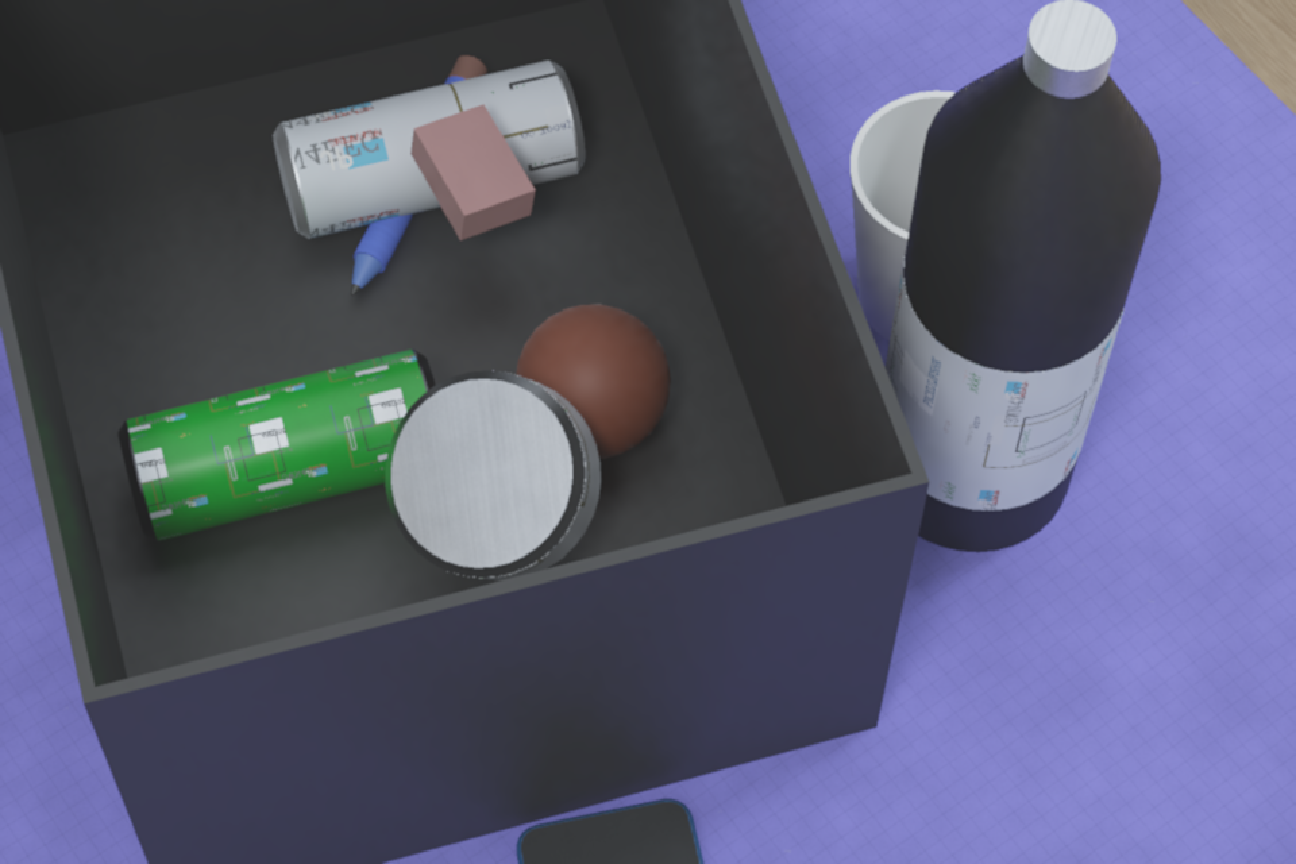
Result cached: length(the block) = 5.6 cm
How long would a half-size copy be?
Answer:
2.8 cm.
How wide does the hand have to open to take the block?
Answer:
3.9 cm.
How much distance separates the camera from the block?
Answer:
126.9 cm.
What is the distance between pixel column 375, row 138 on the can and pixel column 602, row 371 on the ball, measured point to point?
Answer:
16.7 cm.
